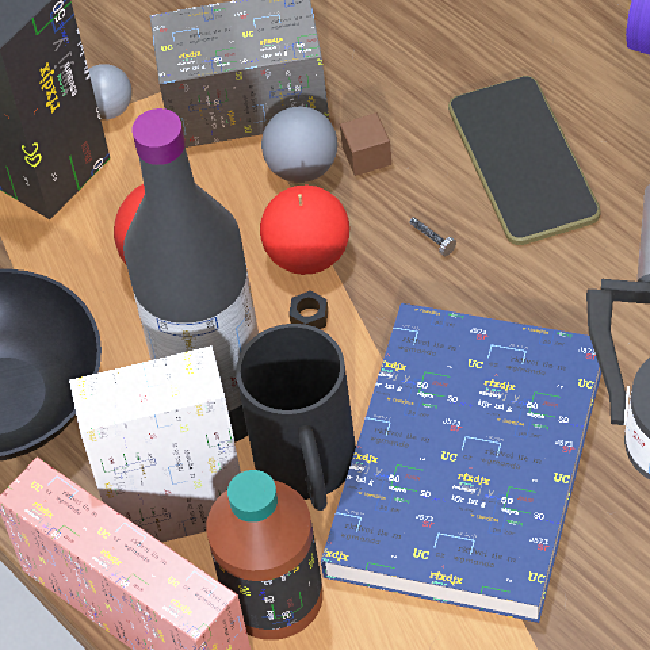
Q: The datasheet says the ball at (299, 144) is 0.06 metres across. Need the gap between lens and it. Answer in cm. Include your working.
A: Real size ≈ 6.0 cm (as stated)
Endpoints: (262, 144), (336, 144)
Size in pixels = 336 - 262 = 74 px
Focal length ≈ 2320 px
Depth = focal length × real size / size in pixels = 2320 × 6.0 / 74 = 188.1 cm
